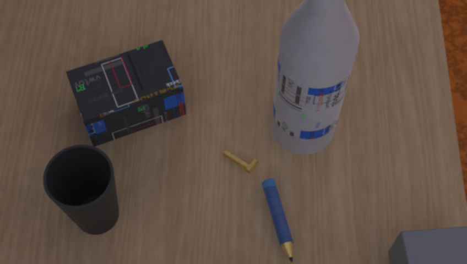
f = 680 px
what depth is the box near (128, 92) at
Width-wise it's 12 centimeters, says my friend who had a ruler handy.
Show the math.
Real span = 12.0 cm (given)
Edges: (79, 109), (177, 74)
Apparent span = √((177 - 79)² + (109 - 74)²) = 104 px
Depth = focal length · real span / apparent span = 680 · 12.0 / 104 = 78.5 cm
